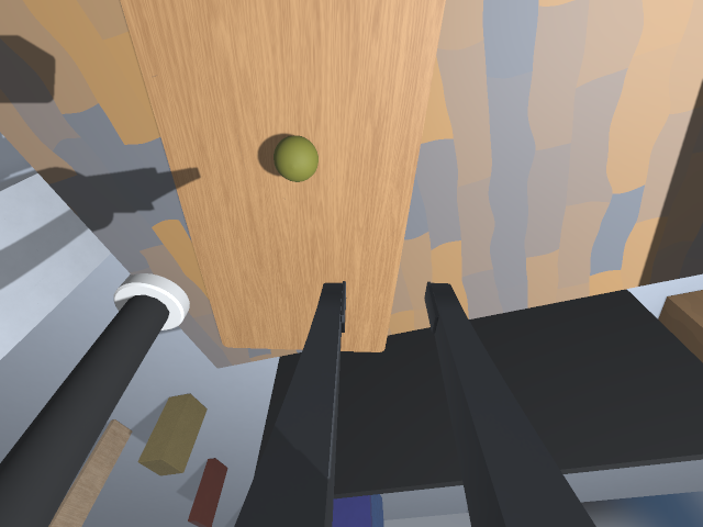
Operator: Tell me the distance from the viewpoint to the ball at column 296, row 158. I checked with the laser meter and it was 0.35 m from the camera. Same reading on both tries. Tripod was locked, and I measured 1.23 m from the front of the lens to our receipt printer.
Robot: 0.35 m
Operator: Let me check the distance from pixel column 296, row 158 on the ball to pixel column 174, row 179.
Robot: 0.18 m
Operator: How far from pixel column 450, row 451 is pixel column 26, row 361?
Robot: 3.11 m
